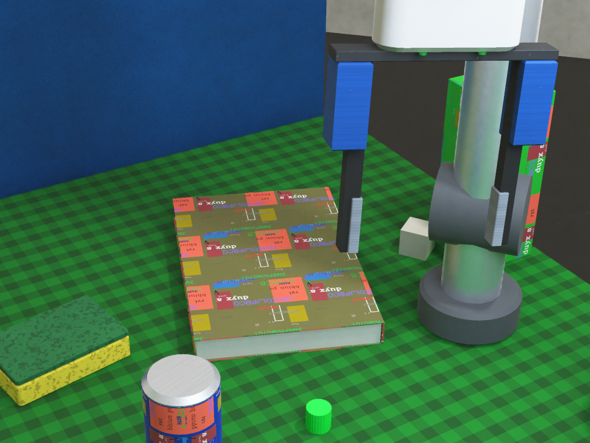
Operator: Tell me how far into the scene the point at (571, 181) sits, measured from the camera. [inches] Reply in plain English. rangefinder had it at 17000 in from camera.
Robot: Roughly 100.3 in. The 17000 in figure must have the wrong number or unit.
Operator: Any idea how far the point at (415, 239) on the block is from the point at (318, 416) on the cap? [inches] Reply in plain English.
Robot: Around 11.1 in, point to point.
